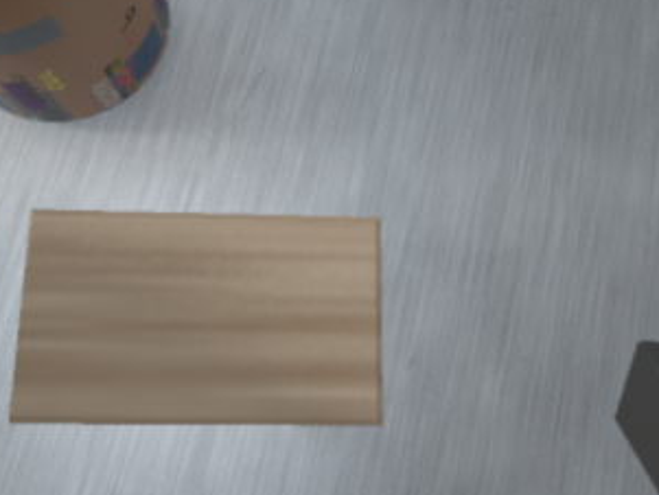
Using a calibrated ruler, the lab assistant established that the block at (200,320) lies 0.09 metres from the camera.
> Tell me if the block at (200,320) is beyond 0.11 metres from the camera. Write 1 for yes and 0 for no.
0
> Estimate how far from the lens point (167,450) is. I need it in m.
0.11 metres.
